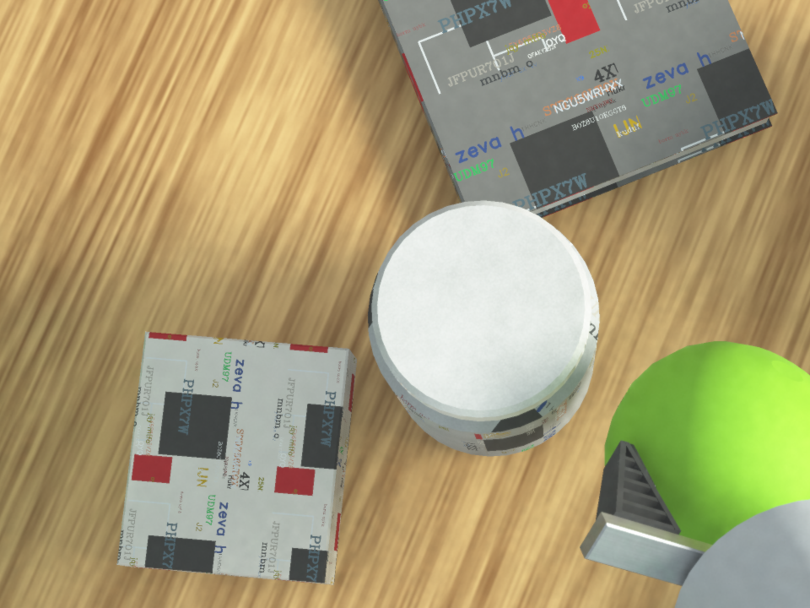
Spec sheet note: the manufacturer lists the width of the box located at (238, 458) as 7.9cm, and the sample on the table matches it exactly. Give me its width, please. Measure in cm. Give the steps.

True size = 7.9 cm (from the question)
No estimate is needed, so the answer is 7.9 cm.
